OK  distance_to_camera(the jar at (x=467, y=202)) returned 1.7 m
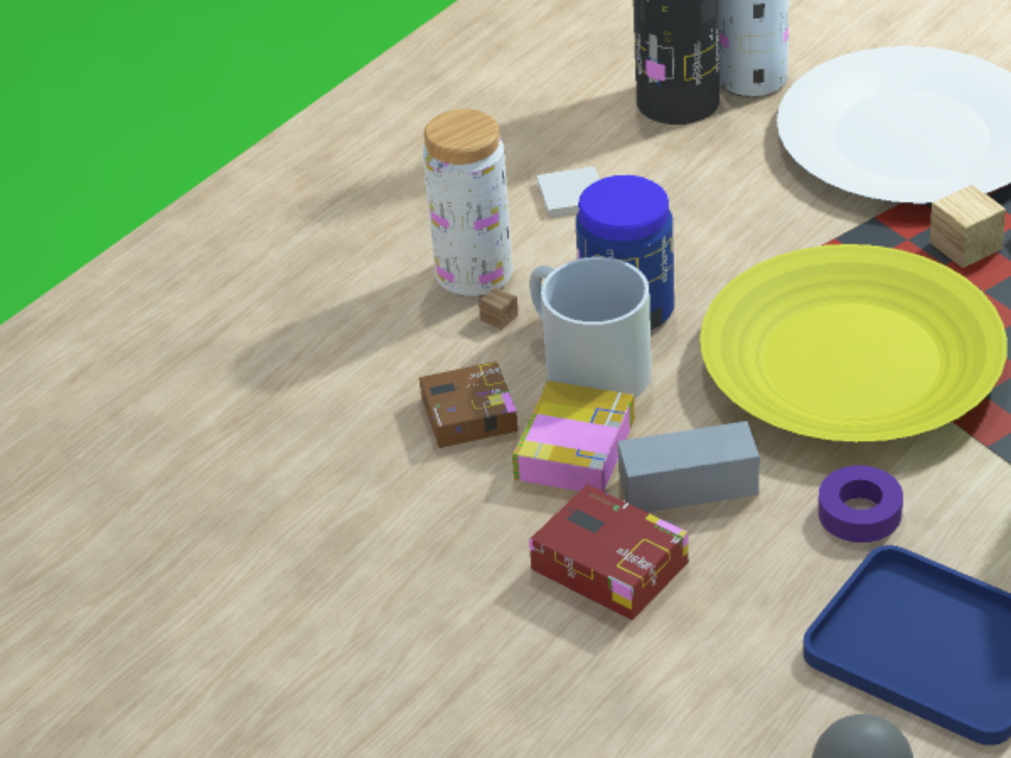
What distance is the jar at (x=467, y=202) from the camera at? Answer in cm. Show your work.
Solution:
Distance from the camera ~ 170.0 cm (from the question)
No estimate is needed, so the answer is 170.0 cm.
